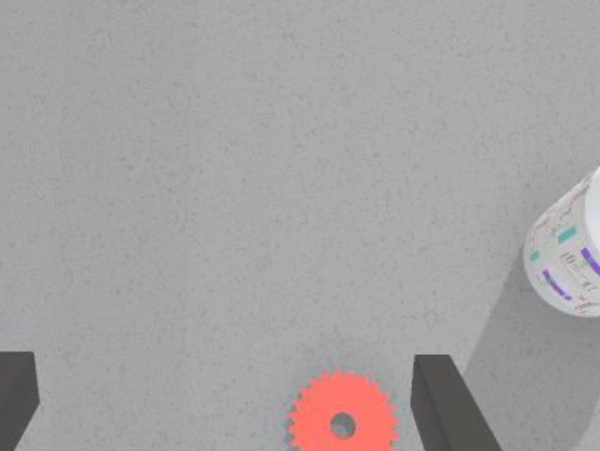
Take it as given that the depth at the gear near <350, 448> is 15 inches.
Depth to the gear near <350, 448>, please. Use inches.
15 inches
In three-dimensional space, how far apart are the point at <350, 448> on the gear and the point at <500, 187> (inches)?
6.9 inches
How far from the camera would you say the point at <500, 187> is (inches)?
16.5 inches
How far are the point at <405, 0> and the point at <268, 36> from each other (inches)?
3.6 inches
